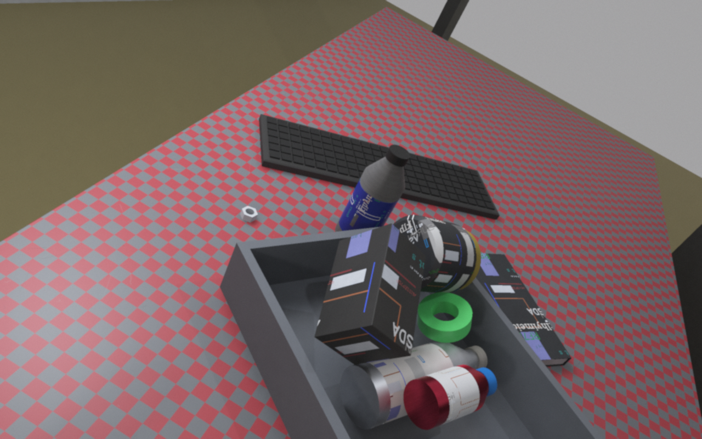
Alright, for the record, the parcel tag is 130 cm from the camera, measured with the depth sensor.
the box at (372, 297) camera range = 55.2 cm
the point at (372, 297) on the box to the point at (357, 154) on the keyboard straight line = 47.4 cm
